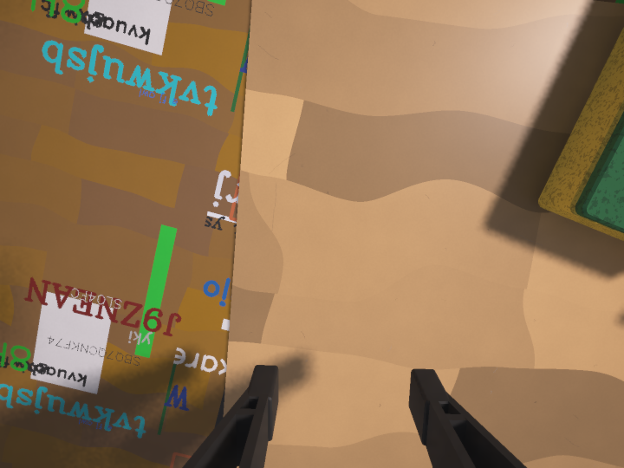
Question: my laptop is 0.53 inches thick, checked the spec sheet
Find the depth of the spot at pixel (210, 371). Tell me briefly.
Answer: 8 inches or so.

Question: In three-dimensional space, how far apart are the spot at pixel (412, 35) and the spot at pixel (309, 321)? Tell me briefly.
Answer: approx 5 inches

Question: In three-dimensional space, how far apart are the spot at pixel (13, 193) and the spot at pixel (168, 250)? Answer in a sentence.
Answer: It comes to 3 inches.

